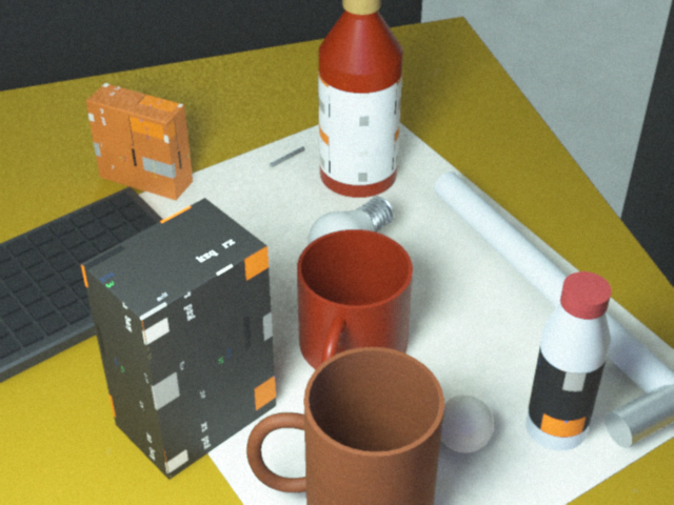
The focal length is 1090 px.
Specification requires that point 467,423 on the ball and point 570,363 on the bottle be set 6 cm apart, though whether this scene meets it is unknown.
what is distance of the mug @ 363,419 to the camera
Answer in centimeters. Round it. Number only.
72

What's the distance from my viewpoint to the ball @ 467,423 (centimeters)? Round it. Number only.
73

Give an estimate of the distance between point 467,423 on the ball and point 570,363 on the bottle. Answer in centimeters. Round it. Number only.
8

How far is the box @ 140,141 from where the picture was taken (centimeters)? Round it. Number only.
92

